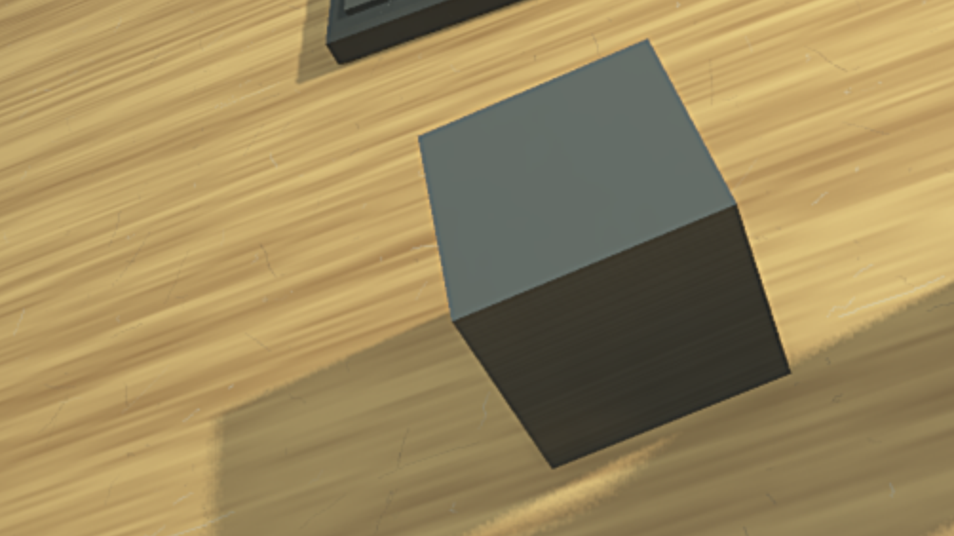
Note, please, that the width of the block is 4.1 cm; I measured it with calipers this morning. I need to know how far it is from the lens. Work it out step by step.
Real size ≈ 4.1 cm (your figure)
Opposite edges: (450, 318), (734, 199)
Size in the image = √((734 − 450)² + (318 − 199)²) = 308 px
Focal length ≈ 1010 px
Distance from the camera = focal length × real size ÷ size in the image = 1010 × 4.1 ÷ 308 = 13.4 cm
